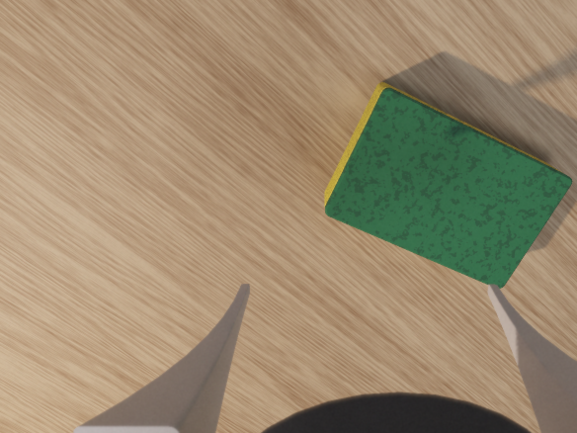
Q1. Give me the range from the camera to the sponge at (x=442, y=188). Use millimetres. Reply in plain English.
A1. Roughly 248 mm.

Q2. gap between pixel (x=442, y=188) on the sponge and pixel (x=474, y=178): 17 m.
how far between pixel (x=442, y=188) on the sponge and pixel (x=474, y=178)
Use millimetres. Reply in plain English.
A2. Roughly 17 mm. The 17 m figure must have the wrong number or unit.

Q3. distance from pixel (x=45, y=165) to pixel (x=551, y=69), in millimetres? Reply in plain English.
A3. Straight line: 283 mm.

